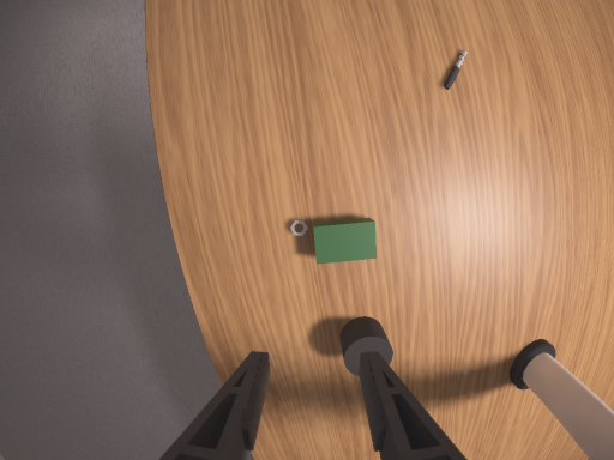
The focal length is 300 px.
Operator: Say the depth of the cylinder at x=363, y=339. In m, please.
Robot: Roughly 0.302 metres.
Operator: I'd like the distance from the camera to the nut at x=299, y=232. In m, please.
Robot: It's roughly 0.321 metres from the lens.
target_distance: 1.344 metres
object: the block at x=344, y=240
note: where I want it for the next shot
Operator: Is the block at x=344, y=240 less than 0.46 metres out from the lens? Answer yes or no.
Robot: Yes
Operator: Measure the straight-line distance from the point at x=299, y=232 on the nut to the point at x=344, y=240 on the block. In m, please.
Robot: My estimate is 0.05 metres.
